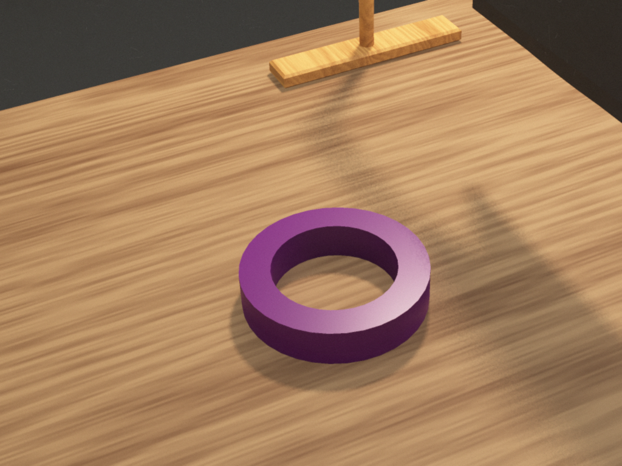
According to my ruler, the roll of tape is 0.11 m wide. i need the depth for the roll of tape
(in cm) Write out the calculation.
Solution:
Real span: about 11.0 cm (given)
Endpoints: (240, 285), (429, 285)
Span in the image = 429 - 240 = 189 px
Focal length: about 1050 px
Depth = focal length * real span / span in the image = 1050 * 11.0 / 189 = 61.1 cm
